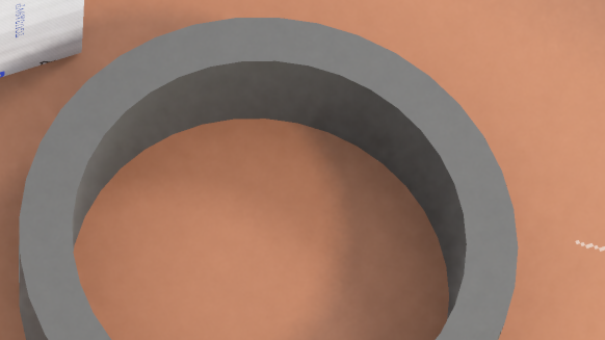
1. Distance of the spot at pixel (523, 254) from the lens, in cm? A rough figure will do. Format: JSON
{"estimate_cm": 57}
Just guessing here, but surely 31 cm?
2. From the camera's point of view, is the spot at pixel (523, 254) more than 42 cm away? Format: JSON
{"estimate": true}
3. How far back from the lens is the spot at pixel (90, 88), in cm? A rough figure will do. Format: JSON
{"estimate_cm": 55}
